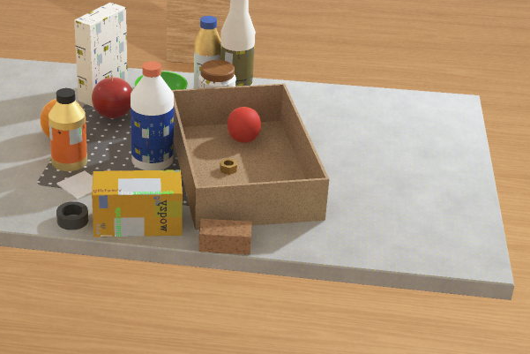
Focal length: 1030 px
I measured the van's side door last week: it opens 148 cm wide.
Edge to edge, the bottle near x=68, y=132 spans 6 cm.
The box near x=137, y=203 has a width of 13 cm.
